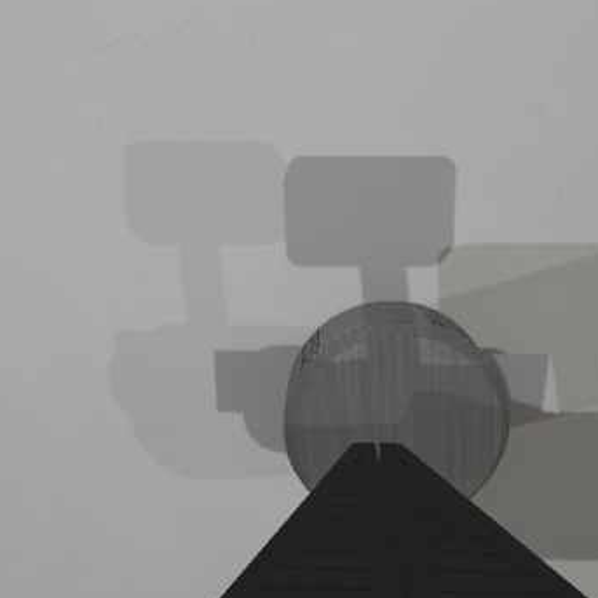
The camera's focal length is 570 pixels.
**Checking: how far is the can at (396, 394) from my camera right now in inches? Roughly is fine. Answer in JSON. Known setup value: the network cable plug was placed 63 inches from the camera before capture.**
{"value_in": 8}

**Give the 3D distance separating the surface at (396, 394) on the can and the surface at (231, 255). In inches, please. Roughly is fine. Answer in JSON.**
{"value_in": 3}

